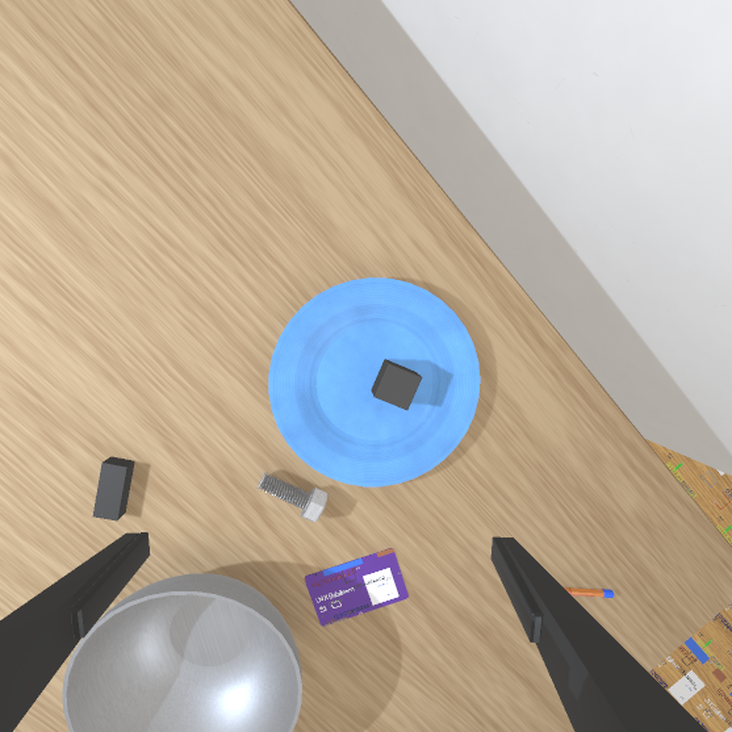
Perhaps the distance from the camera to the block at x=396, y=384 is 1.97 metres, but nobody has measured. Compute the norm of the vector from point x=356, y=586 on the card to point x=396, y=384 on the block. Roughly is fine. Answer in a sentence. The direct distance between point x=356, y=586 on the card and point x=396, y=384 on the block works out to 0.2 metres.
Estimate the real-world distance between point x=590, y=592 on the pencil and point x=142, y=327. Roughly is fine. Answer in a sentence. The vector from point x=590, y=592 on the pencil to point x=142, y=327 has a length of 0.47 metres.
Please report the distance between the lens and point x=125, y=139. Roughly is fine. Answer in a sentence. Measured from the camera, point x=125, y=139 is 0.32 metres away.
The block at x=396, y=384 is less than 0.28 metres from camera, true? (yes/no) no
